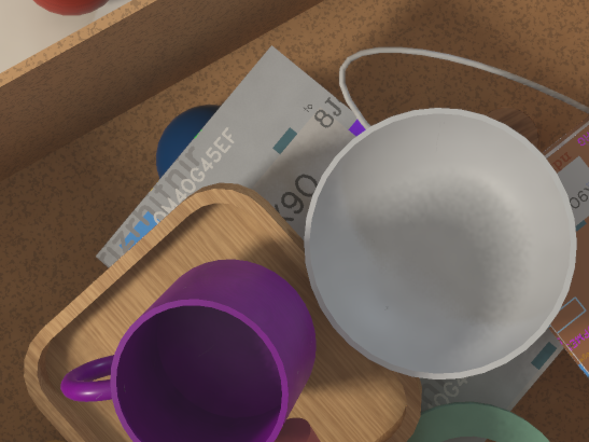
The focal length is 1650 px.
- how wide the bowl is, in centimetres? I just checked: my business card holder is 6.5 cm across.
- 13.8 cm
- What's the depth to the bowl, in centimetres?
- 87.2 cm
